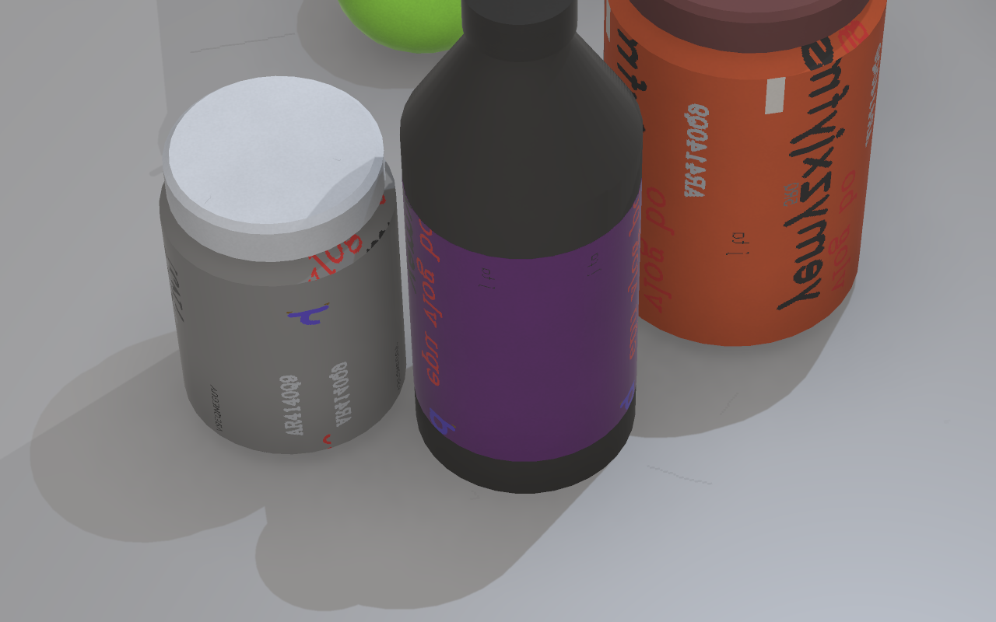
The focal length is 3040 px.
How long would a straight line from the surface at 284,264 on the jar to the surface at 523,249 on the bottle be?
7 centimetres.
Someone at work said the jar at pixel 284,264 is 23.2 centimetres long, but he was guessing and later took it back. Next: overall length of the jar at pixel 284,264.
11.1 centimetres.
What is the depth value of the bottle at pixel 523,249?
80.3 centimetres.
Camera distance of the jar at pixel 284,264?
82.9 centimetres.
